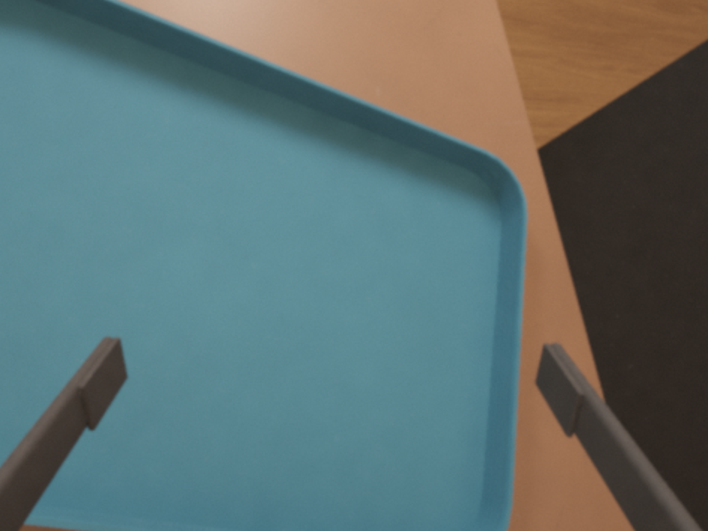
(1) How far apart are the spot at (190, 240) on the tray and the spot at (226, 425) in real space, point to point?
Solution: 73 mm
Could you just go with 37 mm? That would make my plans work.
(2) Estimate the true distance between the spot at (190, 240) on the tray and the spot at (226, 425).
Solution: 73 mm
